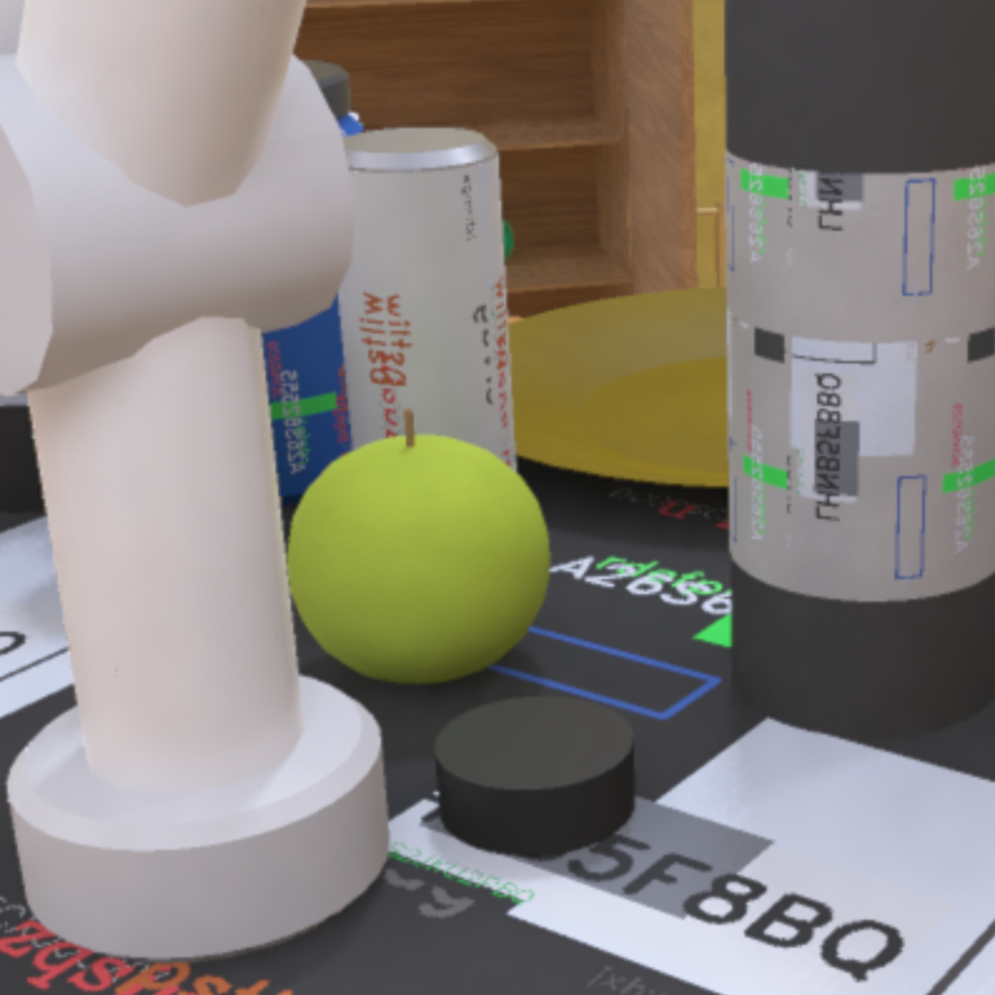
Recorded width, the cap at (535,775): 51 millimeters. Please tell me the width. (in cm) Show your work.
Real size ≈ 5.1 cm (from the question)
No estimate is needed, so the answer is 5.1 cm.
